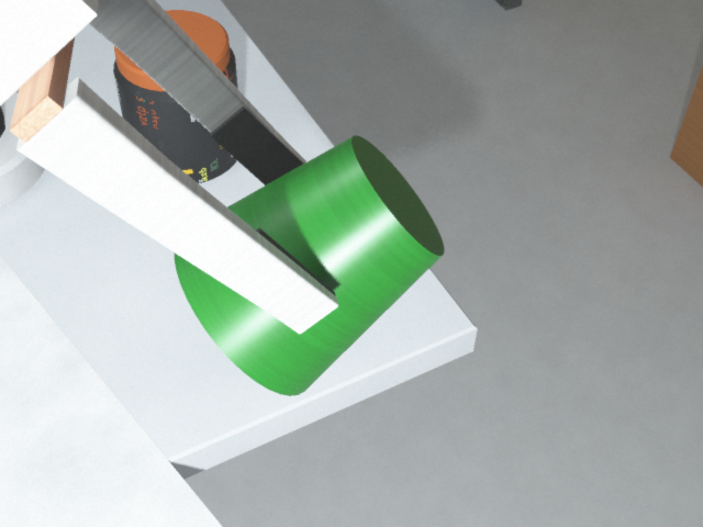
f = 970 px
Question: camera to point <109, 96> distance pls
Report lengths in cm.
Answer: 80.9 cm, roughly.

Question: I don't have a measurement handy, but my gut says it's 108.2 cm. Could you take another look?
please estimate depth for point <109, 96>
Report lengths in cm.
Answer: Its depth is about 80.9 cm.

